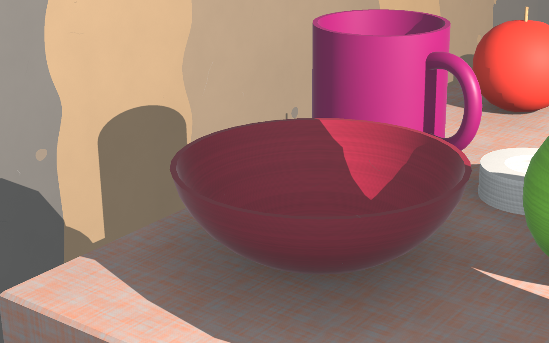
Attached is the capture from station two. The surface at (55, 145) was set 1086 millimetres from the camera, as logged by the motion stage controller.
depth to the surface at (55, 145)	1086 millimetres
